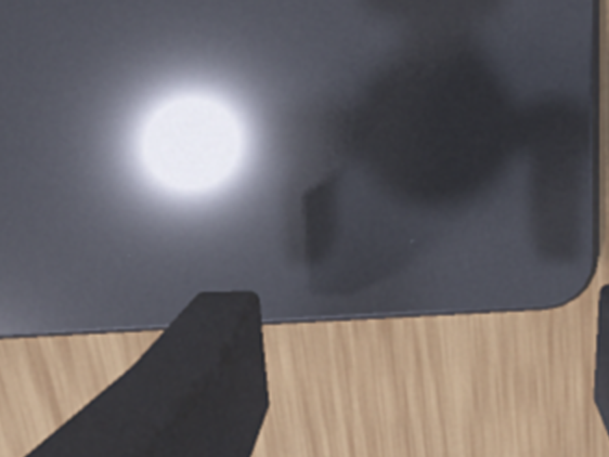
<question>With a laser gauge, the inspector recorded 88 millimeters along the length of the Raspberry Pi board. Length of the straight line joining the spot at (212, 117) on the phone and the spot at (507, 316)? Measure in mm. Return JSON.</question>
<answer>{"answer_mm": 66}</answer>
